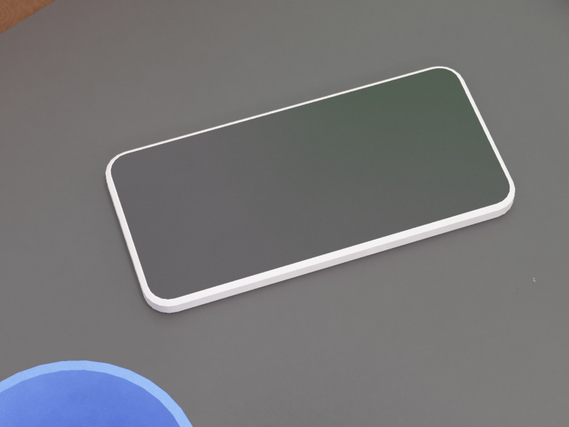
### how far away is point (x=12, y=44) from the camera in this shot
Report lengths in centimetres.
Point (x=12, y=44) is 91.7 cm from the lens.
91.7 cm.

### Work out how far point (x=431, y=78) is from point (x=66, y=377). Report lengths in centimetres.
32 cm.

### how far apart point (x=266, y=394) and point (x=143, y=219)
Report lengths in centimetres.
11.5 cm.

